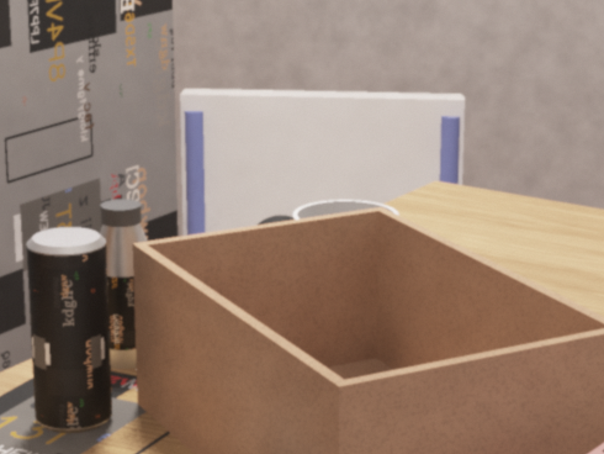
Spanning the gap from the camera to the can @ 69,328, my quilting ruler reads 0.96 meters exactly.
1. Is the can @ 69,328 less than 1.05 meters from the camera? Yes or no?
yes
